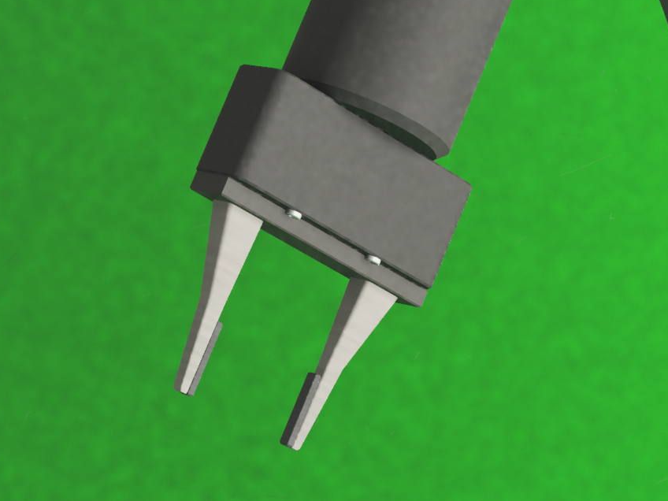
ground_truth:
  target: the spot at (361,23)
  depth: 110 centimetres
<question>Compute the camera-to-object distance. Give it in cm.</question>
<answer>110 centimetres</answer>
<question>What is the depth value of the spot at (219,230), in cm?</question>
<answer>109 centimetres</answer>
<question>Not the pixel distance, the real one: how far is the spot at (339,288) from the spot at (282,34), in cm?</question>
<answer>32.6 centimetres</answer>
